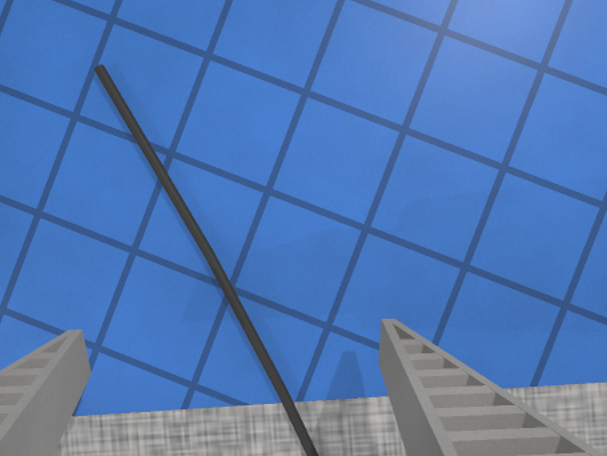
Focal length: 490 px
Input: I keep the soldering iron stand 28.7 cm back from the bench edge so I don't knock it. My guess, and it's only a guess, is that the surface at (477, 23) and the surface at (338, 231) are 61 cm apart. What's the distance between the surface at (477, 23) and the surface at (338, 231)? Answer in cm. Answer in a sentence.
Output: It comes to 8 cm.
